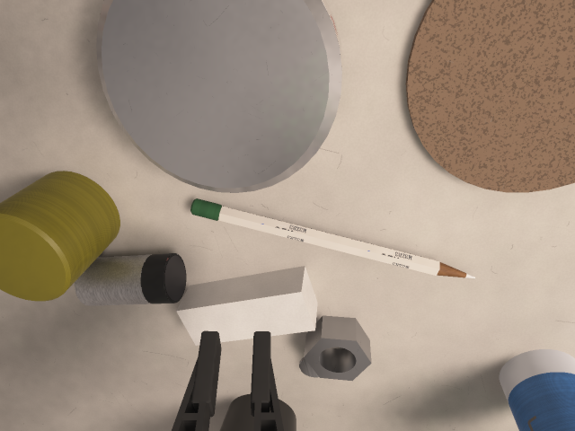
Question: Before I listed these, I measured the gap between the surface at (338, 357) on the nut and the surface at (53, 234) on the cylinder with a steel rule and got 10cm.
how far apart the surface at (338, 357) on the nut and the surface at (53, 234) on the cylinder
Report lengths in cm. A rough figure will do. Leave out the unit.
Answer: 10

